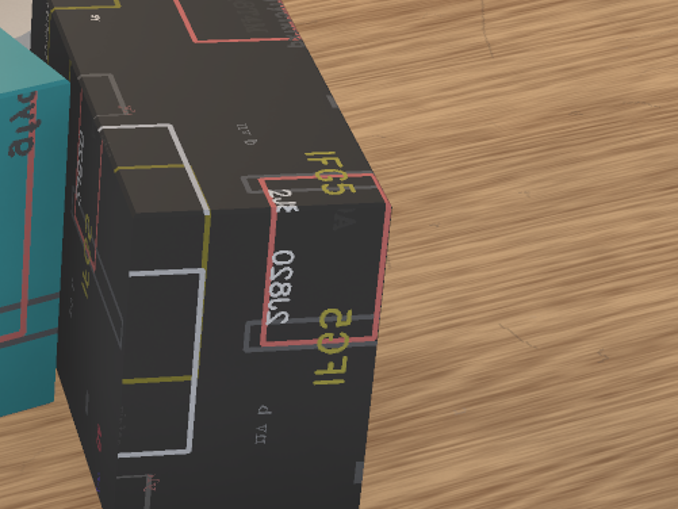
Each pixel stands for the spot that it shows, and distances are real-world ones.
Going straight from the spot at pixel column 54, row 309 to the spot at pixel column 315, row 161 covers 8 cm.
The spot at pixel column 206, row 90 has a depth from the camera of 73 cm.
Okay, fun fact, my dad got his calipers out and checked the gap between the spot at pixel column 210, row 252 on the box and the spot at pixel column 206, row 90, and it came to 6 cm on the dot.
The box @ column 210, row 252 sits 72 cm from the camera.
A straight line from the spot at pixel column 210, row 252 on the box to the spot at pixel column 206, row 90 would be 6 cm long.
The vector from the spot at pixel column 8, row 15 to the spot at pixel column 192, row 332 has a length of 20 cm.
